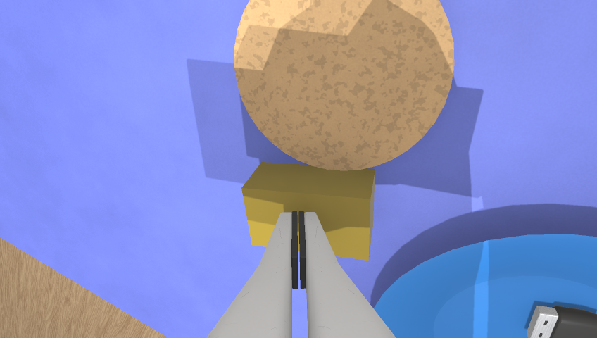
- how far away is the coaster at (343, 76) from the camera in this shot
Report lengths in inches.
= 6
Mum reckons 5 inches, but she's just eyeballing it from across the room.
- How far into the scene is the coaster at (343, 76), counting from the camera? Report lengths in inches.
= 6
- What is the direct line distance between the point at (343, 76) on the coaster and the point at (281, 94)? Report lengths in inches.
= 1
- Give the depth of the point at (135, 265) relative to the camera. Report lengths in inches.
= 10
